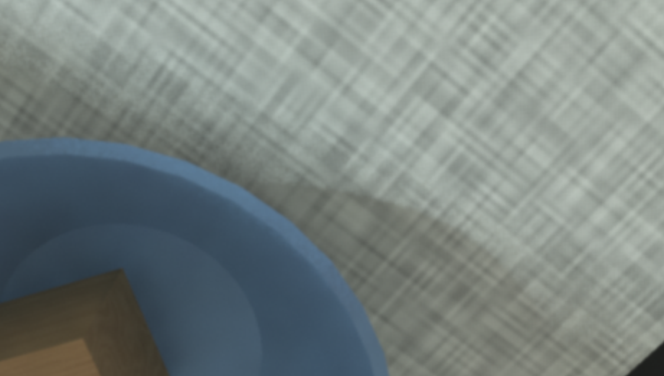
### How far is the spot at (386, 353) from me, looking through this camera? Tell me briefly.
Around 190 mm.

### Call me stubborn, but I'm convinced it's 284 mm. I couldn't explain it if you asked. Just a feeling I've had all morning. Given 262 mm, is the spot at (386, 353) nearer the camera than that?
Yep.

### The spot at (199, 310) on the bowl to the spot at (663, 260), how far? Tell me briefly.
About 111 mm apart.

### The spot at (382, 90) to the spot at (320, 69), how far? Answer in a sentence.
I'd say 14 mm.

